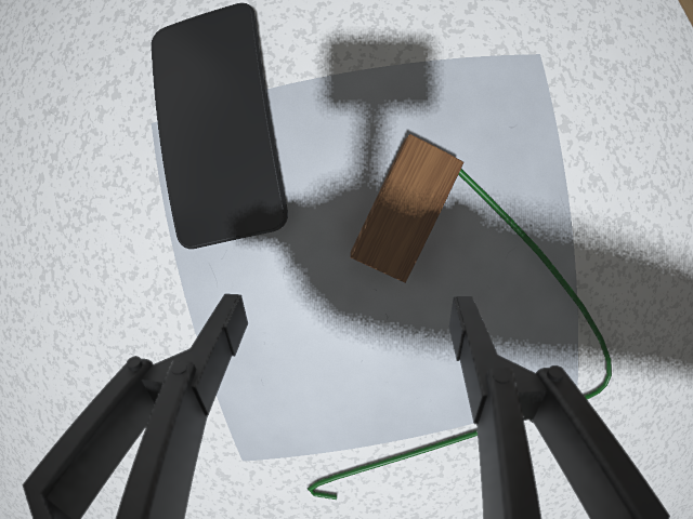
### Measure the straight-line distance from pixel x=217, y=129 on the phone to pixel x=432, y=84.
0.134 m

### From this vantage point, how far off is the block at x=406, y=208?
0.206 m

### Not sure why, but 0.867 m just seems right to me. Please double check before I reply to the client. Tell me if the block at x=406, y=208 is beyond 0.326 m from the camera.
no

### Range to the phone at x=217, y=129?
0.215 m

